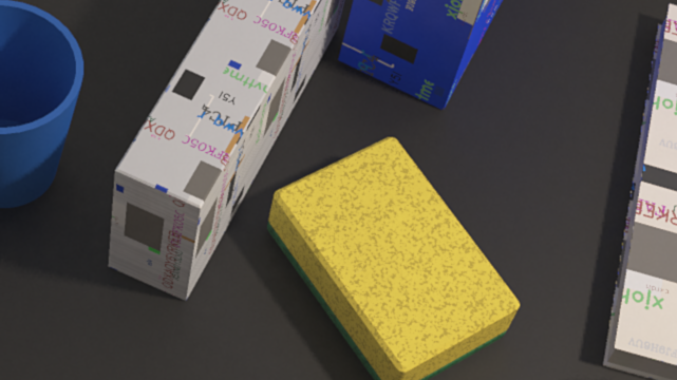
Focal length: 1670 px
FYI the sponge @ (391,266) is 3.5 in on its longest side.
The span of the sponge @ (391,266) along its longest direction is 3.5 in.
